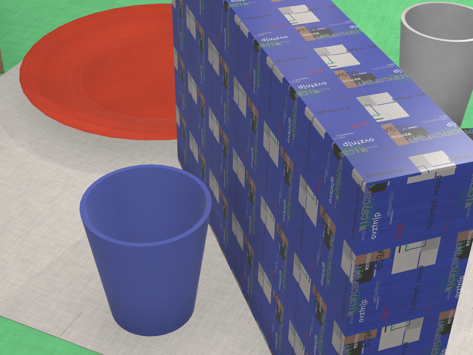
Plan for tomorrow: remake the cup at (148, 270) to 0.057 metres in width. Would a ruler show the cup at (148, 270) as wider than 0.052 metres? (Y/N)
Y.
